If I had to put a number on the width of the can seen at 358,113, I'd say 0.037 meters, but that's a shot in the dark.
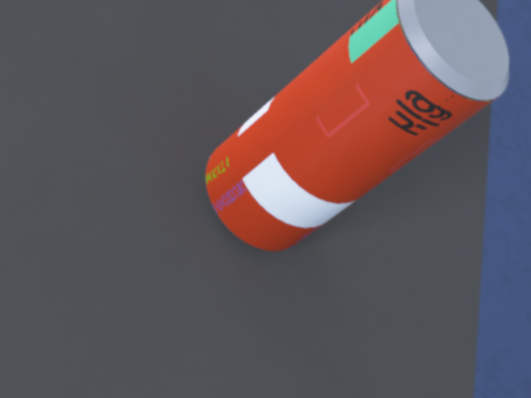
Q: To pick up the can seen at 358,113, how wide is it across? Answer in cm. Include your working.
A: Depth ≈ 42.4 cm
Edges: (309, 65), (400, 167)
Size in pixels = √((400 − 309)² + (167 − 65)²) = 137 px
Focal length ≈ 1120 px
True size = depth × size in pixels / focal length = 42.4 × 137 / 1120 = 5.2 cm
